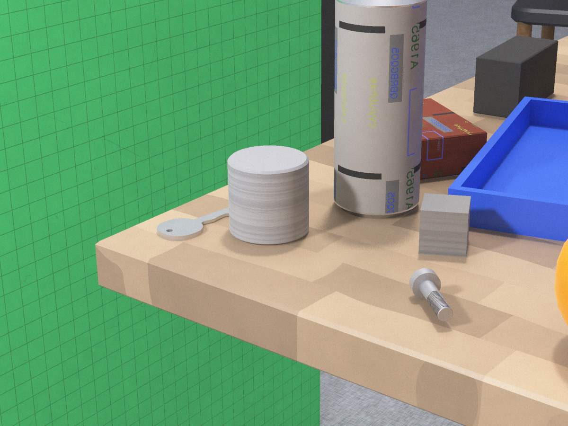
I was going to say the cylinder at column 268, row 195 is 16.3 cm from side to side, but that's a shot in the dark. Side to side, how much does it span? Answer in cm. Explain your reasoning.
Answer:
Distance from the camera: about 62.8 cm
Endpoints: (228, 195), (308, 195)
Apparent size = 308 - 228 = 80 px
Focal length: about 1090 px
True size = distance from the camera * apparent size / focal length = 62.8 * 80 / 1090 = 4.6 cm
